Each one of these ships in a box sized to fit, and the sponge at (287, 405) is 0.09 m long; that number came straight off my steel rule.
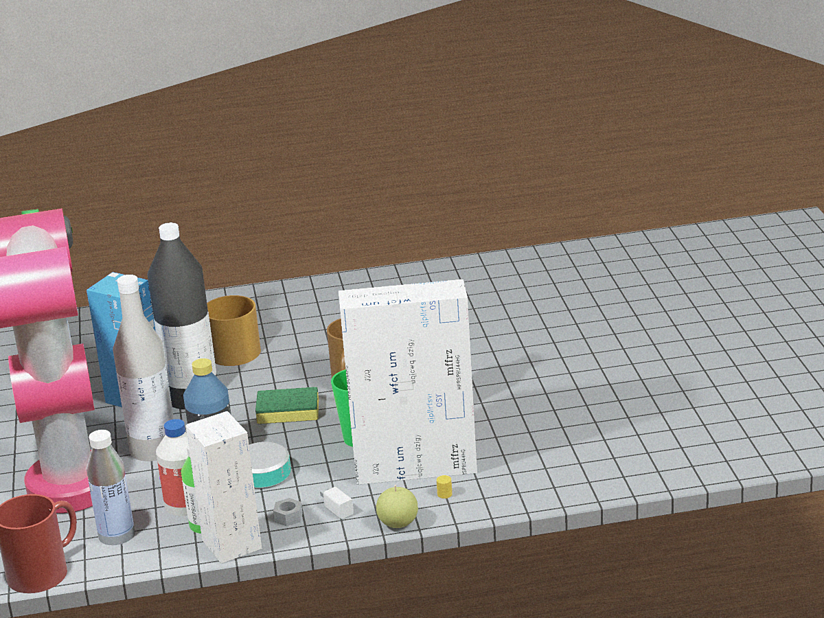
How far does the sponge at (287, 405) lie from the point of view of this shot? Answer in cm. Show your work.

True span ≈ 9.0 cm (your figure)
Opposite edges: (255, 407), (318, 403)
Apparent span = sqrt((318 - 255)^2 + (407 - 403)^2) = 63 px
Focal length ≈ 1770 px
Distance from the camera = focal length * true span / apparent span = 1770 * 9.0 / 63 = 252.9 cm
